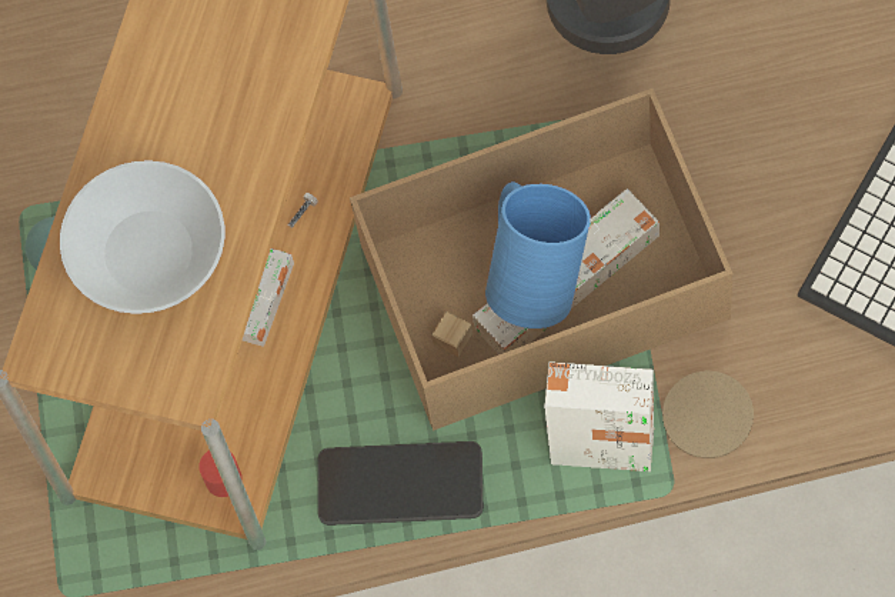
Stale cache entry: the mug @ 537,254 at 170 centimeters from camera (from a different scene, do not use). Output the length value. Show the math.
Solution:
Depth ≈ 299.9 cm
Opposite edges: (527, 327), (548, 185)
Size in the image = √((548 - 527)² + (327 - 185)²) = 144 px
Focal length ≈ 3260 px
Actual size = depth × size in the image / focal length = 299.9 × 144 / 3260 = 13.2 cm
